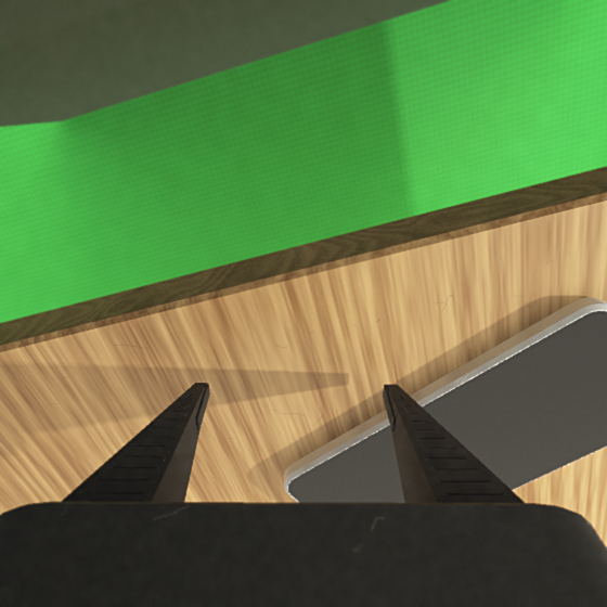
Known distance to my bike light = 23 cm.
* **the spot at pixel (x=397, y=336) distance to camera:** 15 cm
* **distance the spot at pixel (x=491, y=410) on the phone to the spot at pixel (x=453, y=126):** 96 cm
